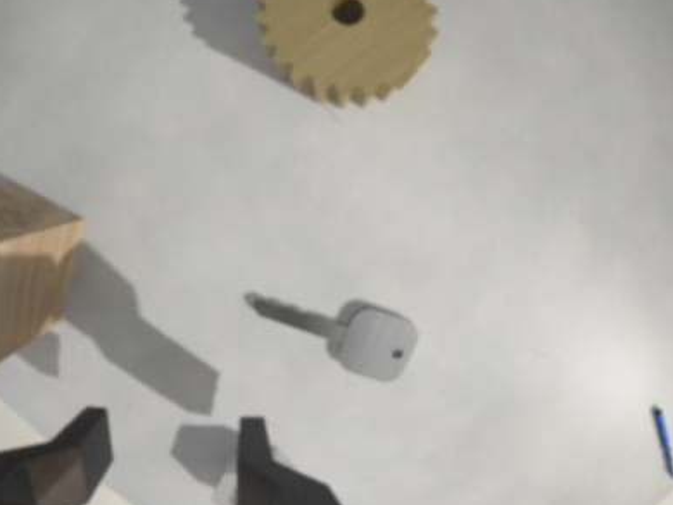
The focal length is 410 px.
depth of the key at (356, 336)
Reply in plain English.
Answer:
Roughly 5.4 inches.
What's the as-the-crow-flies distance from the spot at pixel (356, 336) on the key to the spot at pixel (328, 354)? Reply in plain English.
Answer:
approx 0.5 inches
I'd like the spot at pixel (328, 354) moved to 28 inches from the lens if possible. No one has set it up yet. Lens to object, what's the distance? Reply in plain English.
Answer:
I'd say 5.6 inches.
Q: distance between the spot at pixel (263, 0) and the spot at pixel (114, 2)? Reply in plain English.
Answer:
It comes to 2.6 inches.
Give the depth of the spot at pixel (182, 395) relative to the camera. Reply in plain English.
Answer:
5.8 inches, roughly.
